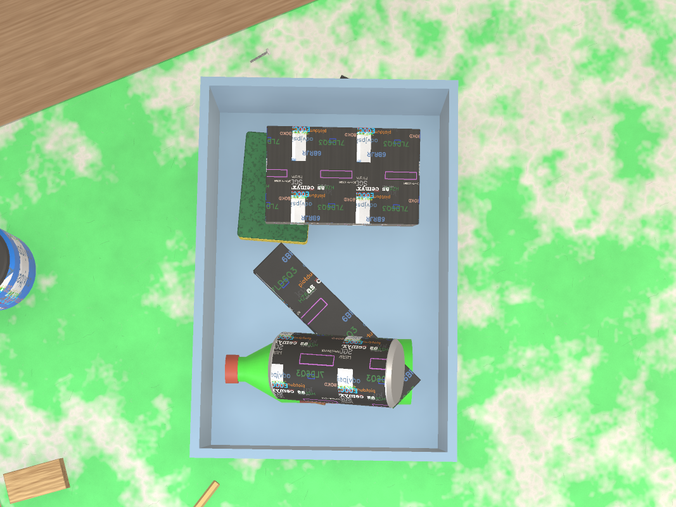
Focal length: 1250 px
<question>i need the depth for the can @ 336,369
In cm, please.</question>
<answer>Its depth is about 118.3 centimetres.</answer>
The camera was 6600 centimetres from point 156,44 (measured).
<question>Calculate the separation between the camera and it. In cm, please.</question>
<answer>It looks closer to 219.1 centimetres, so I'd double-check that 6600 centimetres.</answer>
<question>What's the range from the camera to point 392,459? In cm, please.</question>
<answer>Looks like 121.6 centimetres.</answer>
